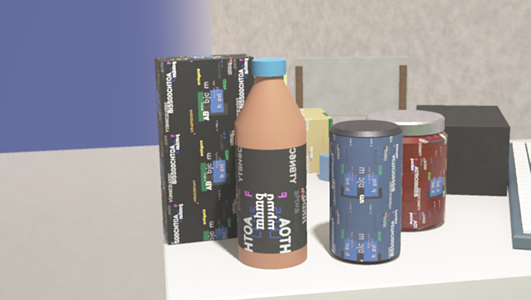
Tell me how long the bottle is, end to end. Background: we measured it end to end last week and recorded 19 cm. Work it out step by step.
Physical size = 19.0 cm, as given
So the length is 19.0 cm.
